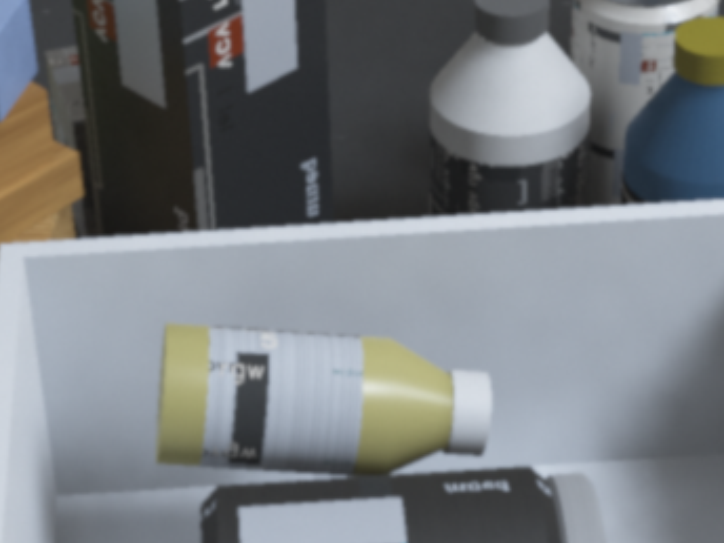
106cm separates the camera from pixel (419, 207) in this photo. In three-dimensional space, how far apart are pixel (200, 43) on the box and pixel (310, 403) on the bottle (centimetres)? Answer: approx. 17.3 cm
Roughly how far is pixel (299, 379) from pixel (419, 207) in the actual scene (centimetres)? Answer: approx. 29.6 cm
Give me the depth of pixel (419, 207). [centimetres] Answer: 106 cm
